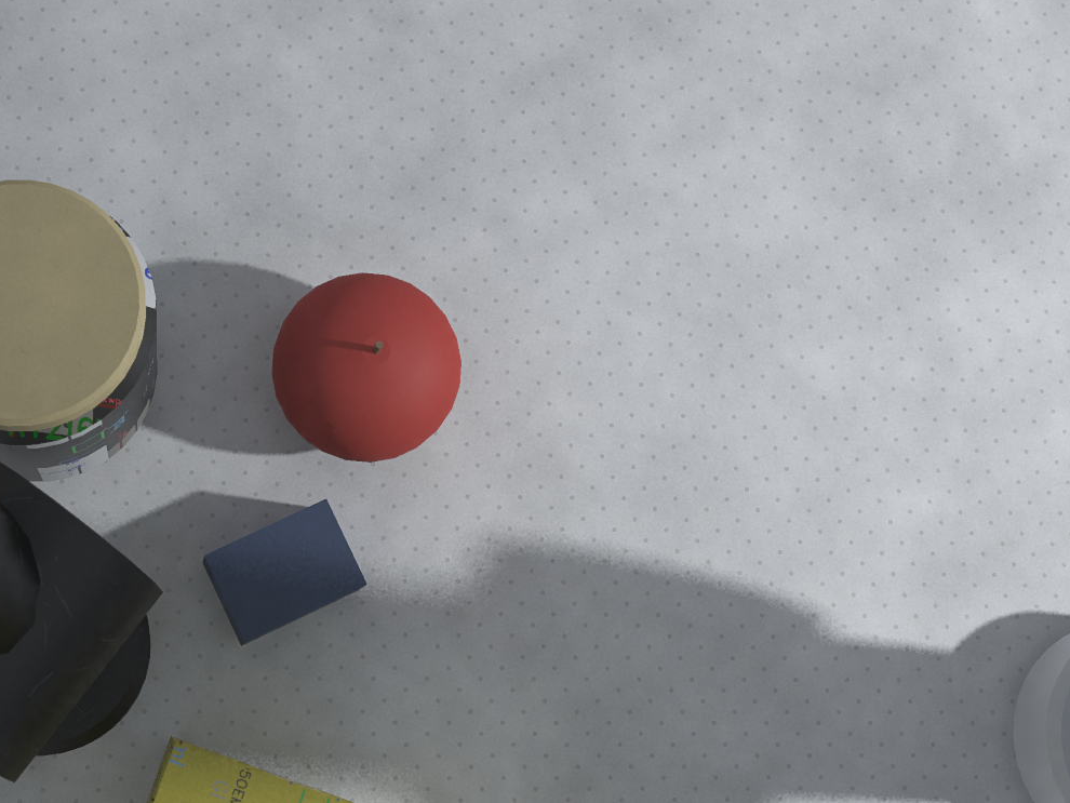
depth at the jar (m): 0.602
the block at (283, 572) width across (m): 0.035
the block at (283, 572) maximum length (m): 0.05
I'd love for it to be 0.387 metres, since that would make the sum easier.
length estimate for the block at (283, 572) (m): 0.05
